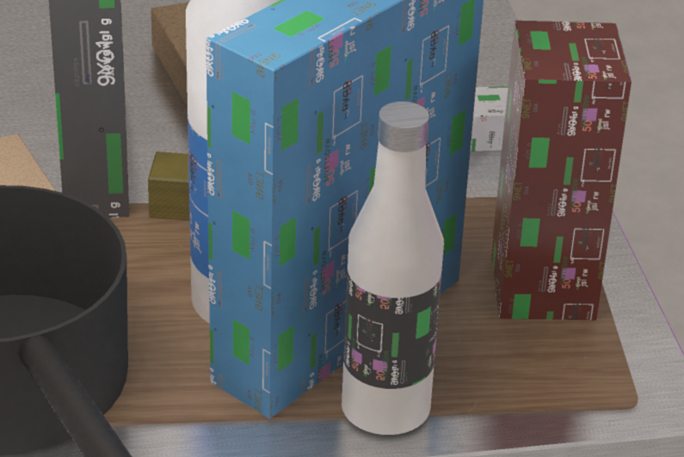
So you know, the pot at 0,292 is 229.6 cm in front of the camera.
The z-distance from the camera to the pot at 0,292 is 229.6 cm.
